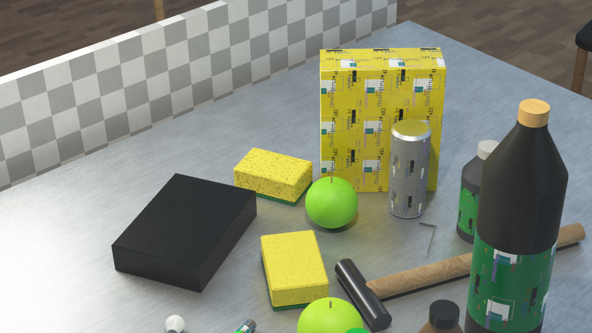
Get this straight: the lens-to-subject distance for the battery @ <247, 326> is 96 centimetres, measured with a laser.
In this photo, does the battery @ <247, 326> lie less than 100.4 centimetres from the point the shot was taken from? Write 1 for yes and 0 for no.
1

